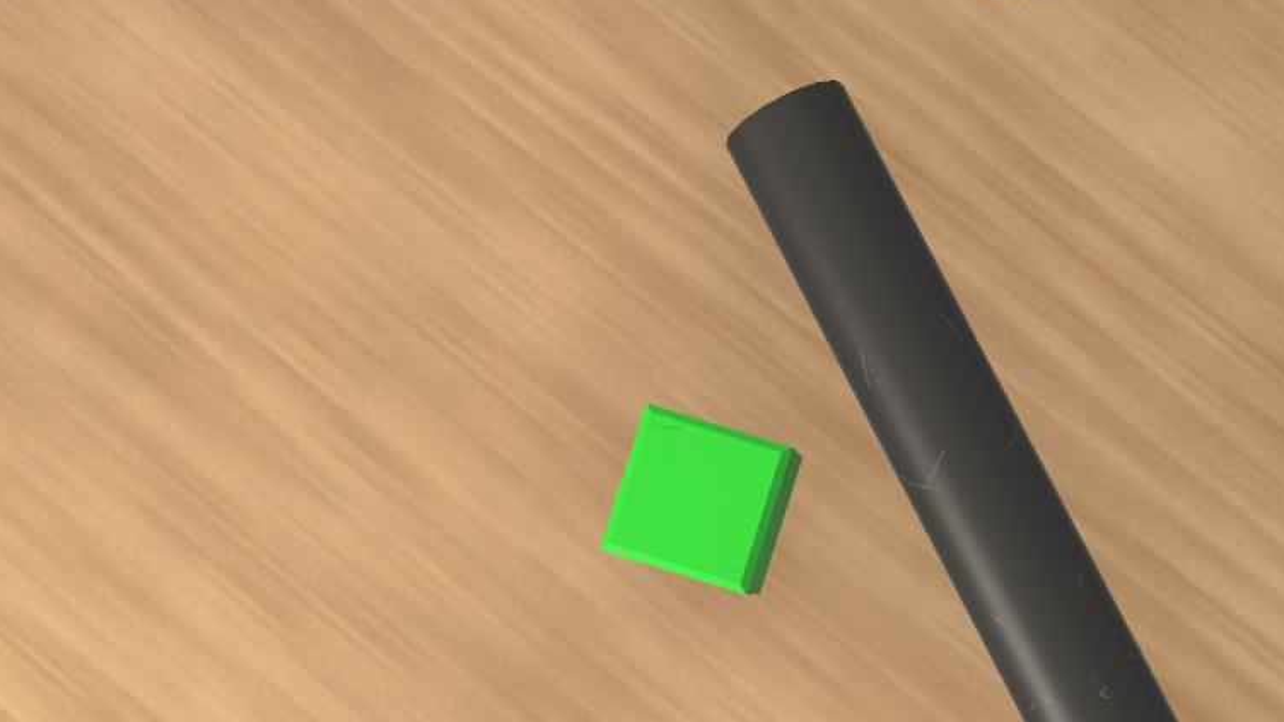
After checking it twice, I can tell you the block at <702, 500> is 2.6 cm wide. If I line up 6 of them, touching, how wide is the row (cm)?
15.6 cm.

